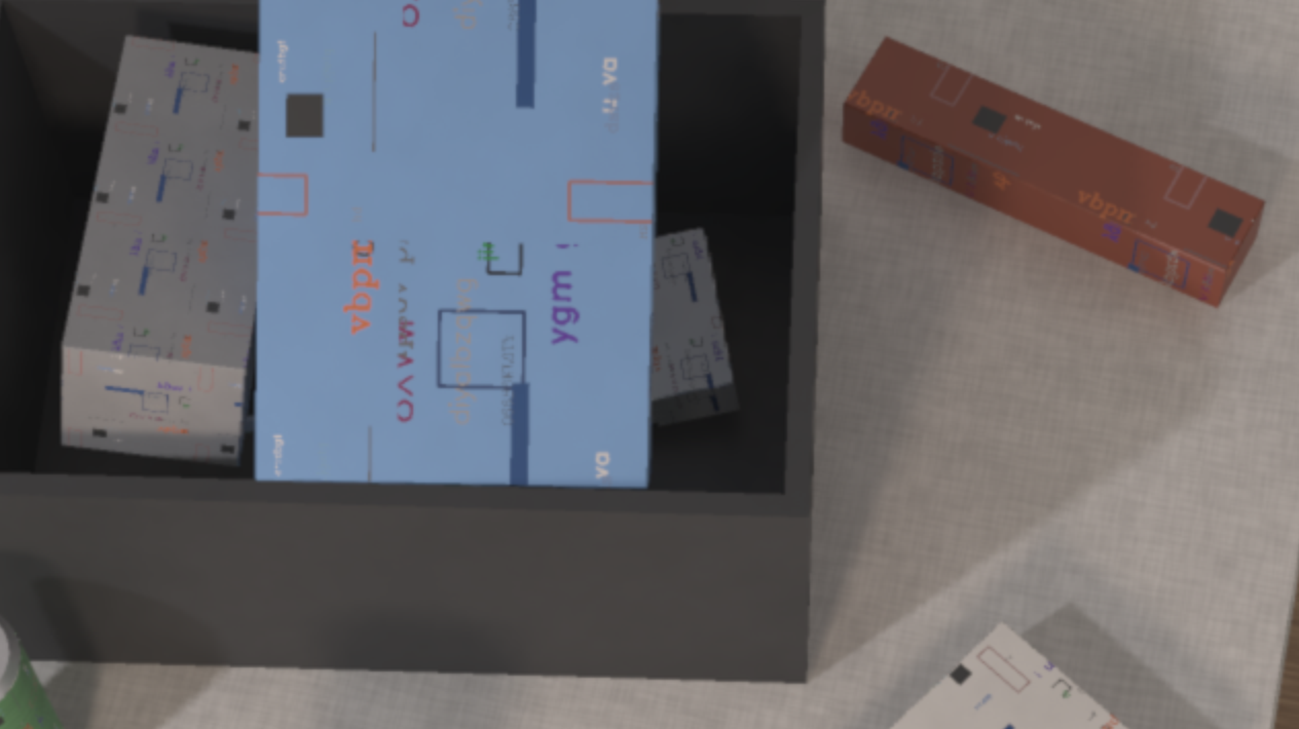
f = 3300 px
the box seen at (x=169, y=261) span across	0.07 m
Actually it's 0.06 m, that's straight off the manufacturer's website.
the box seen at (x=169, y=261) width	0.06 m
